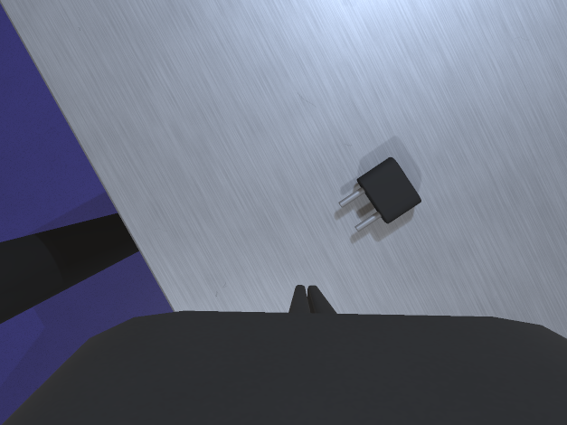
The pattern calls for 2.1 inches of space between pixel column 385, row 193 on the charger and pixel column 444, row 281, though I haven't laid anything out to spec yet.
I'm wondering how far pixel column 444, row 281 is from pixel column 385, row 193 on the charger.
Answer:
~3 inches.
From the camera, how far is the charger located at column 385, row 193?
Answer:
~10.3 inches.
